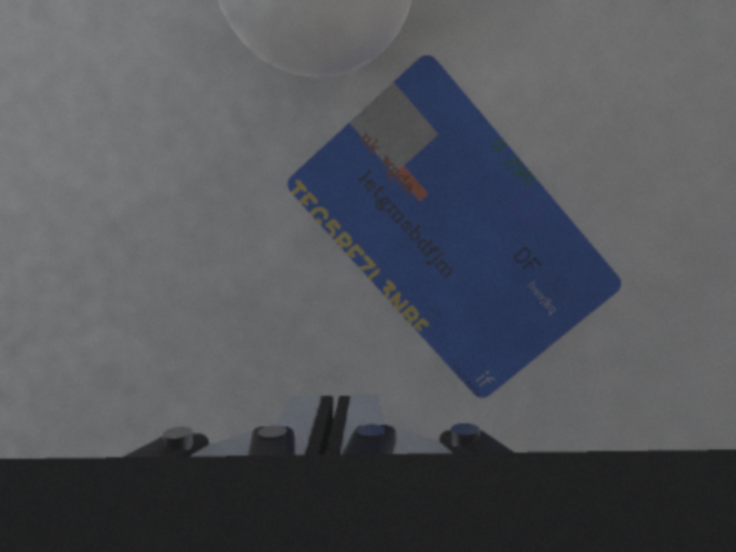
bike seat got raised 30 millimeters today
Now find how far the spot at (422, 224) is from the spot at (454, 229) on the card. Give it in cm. 0.9 cm
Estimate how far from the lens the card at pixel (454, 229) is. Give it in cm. 19.1 cm
